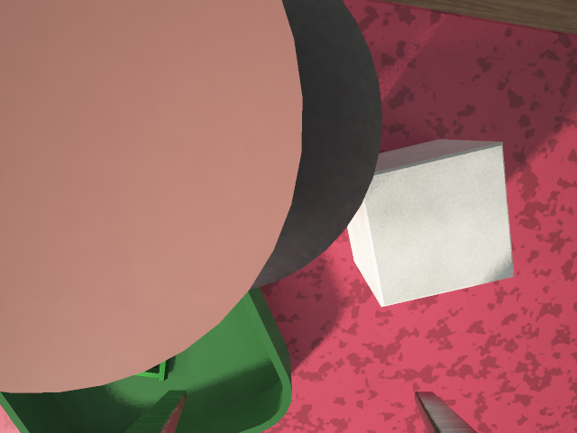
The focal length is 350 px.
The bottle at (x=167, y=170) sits 1.7 centimetres from the camera.
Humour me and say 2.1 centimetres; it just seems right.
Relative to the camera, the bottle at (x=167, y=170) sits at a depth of 1.7 centimetres.
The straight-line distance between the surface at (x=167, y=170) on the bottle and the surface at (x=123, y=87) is 0.4 centimetres.
